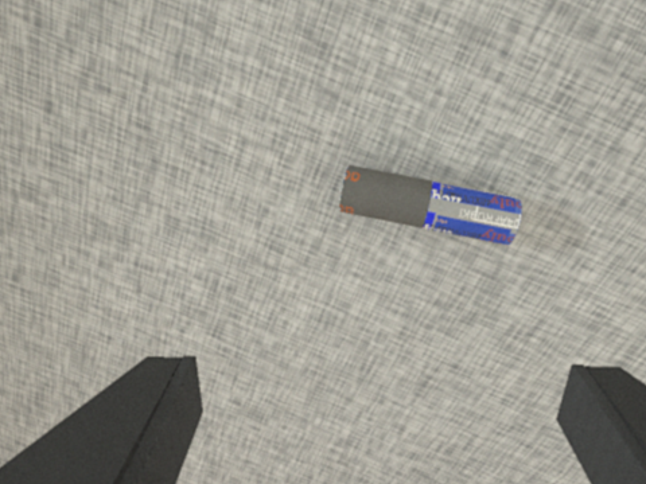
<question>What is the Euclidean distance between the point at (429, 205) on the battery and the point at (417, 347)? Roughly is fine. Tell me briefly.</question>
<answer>Just about 8 cm.</answer>
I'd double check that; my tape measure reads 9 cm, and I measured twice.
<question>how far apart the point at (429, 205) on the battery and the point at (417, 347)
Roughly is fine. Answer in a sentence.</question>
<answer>I get 9 cm.</answer>
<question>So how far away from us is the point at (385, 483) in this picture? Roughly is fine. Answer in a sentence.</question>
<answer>The camera is 29 cm from the point at (385, 483).</answer>
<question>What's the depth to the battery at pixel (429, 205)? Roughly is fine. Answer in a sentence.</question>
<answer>The depth is 19 cm.</answer>
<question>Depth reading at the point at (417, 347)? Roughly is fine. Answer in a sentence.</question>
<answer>That's 24 cm.</answer>
